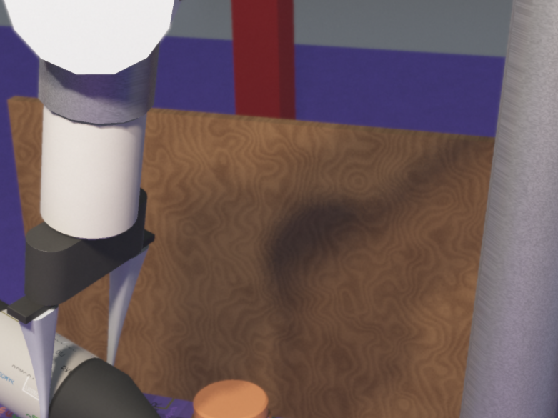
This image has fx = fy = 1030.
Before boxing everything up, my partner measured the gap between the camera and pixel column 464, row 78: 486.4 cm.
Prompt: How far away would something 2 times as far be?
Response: 972.8 cm

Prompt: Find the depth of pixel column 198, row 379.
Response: approximately 152.4 cm

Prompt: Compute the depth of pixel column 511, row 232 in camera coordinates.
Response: approximately 61.2 cm

